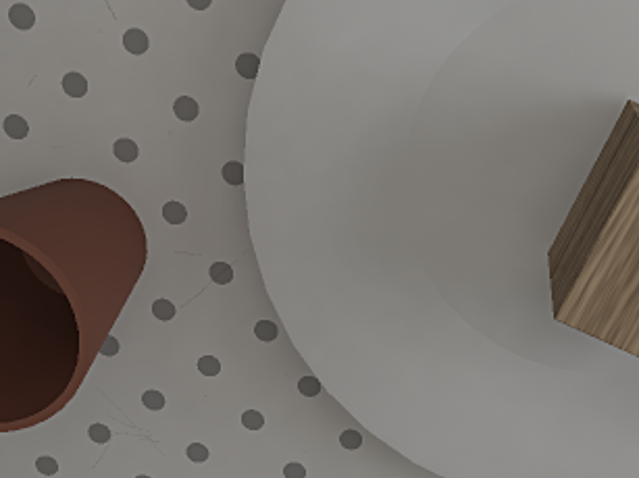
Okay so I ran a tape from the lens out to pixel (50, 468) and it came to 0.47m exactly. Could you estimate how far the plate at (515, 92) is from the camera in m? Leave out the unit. 0.376
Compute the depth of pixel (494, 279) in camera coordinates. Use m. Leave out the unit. 0.4
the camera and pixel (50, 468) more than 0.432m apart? yes
